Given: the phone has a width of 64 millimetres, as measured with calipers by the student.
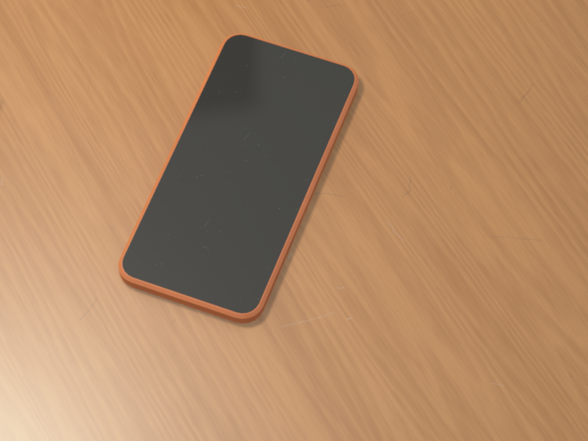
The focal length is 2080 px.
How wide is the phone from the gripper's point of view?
64 millimetres
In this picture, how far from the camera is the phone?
~874 millimetres
